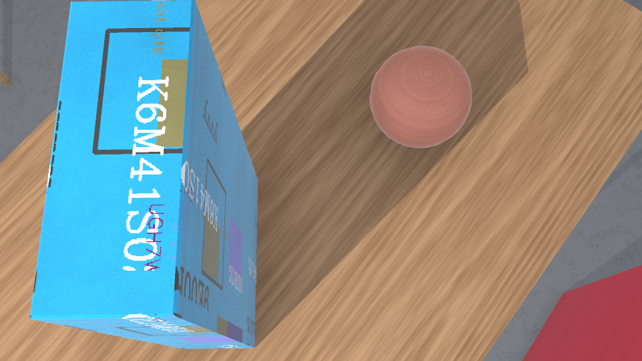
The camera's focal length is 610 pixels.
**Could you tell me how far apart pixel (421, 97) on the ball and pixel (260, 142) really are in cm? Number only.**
10.4

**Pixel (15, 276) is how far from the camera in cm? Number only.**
34.2

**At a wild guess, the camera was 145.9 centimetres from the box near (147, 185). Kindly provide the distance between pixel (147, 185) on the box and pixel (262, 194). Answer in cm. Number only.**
18.9

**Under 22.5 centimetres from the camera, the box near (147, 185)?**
Yes

